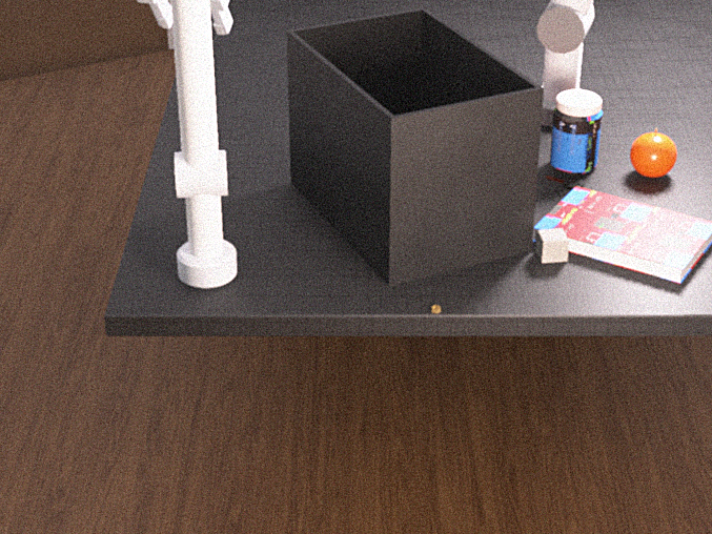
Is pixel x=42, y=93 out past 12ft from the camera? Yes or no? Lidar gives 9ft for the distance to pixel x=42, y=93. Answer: No.
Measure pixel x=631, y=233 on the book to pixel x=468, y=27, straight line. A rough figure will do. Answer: ~2ft.
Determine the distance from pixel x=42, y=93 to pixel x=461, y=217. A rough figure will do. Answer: ~6ft.
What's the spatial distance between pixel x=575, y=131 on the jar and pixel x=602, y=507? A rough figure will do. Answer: ~2ft.
